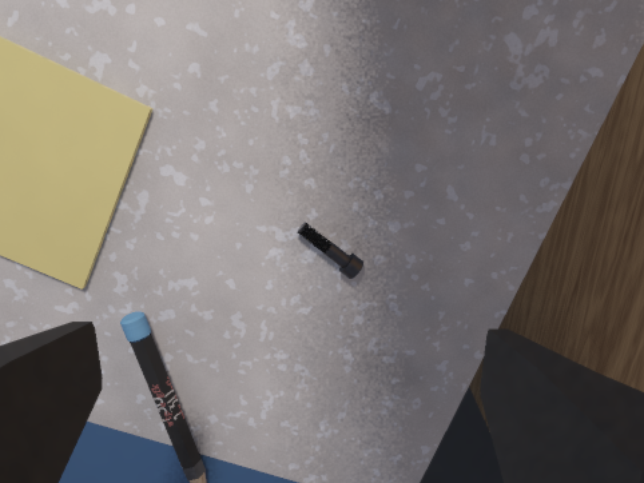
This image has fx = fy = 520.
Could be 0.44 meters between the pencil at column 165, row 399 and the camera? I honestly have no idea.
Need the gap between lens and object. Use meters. 0.228 meters
